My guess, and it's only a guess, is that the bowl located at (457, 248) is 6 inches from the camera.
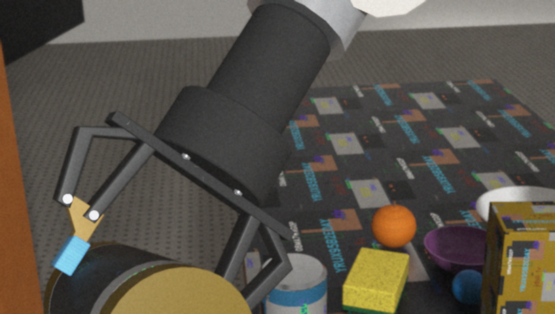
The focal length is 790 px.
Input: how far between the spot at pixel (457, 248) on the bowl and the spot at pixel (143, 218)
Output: 72.3 inches
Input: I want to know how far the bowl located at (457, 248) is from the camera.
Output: 43 inches
